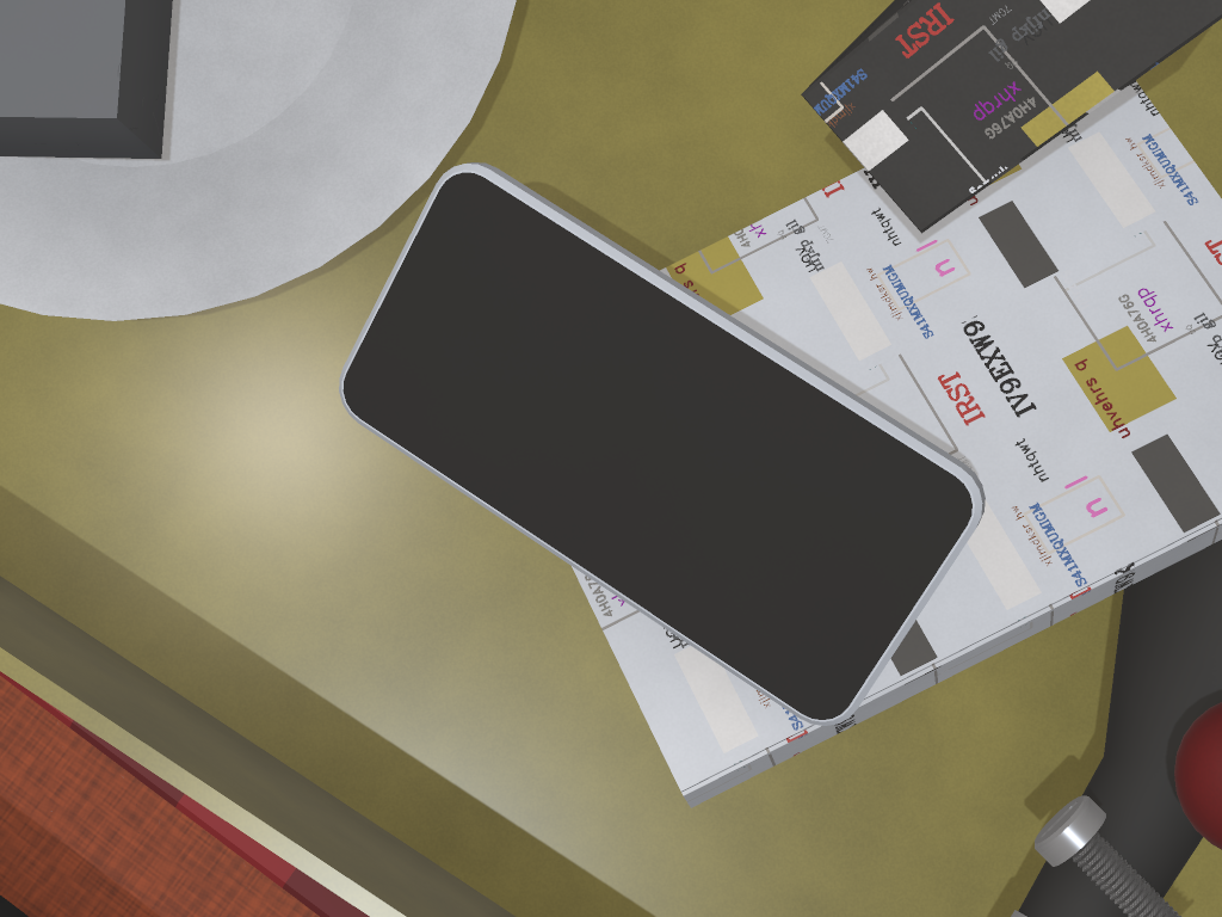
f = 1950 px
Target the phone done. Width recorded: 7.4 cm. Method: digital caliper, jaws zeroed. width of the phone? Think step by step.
True size ≈ 7.4 cm (as stated)
So the width is 7.4 cm.
